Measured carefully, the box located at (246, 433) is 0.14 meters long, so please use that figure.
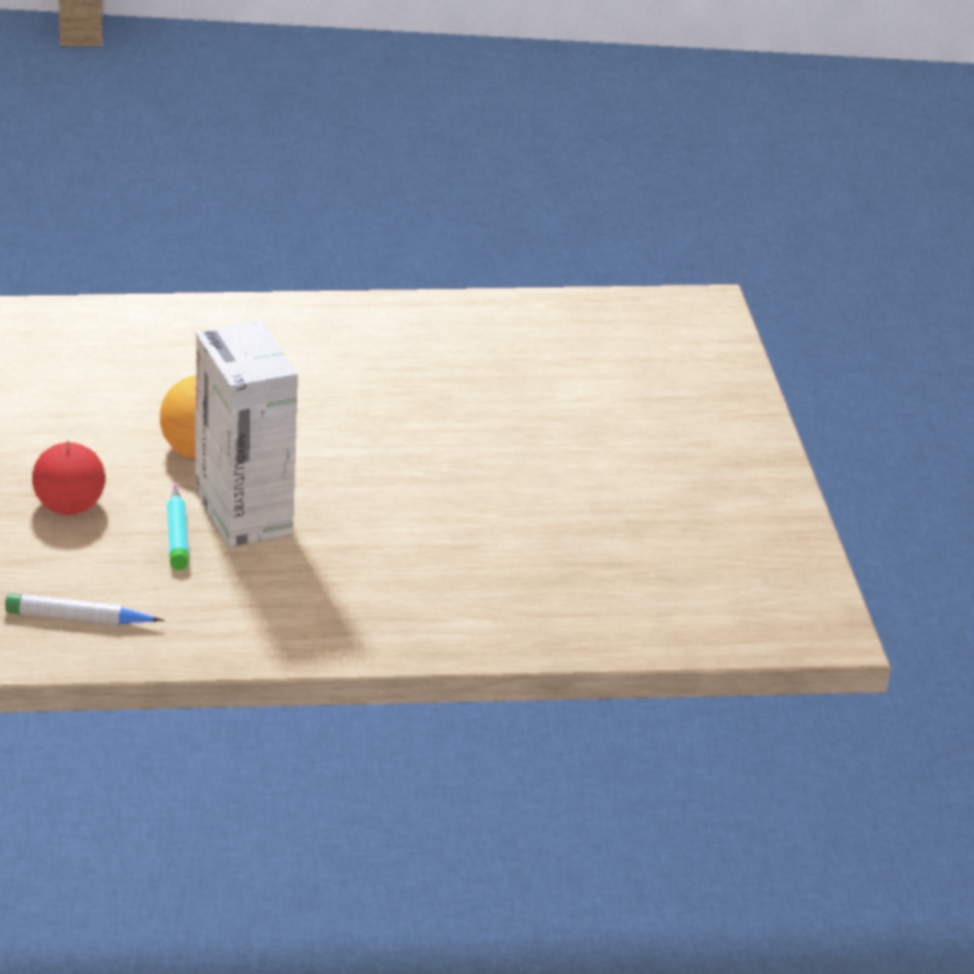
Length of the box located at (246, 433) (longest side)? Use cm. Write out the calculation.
Physical size = 14.0 cm (from the question)
So the length is 14.0 cm.
